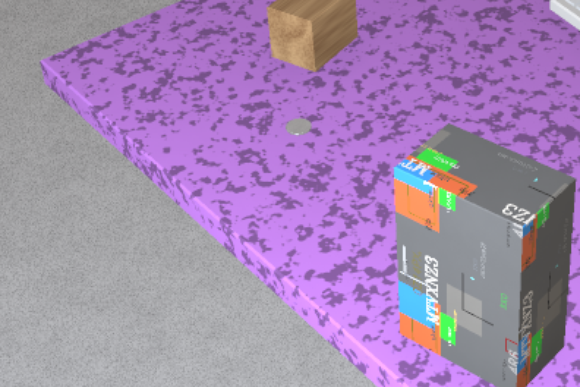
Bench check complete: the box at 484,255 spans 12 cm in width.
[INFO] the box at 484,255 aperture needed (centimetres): 12
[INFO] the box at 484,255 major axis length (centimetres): 17.2
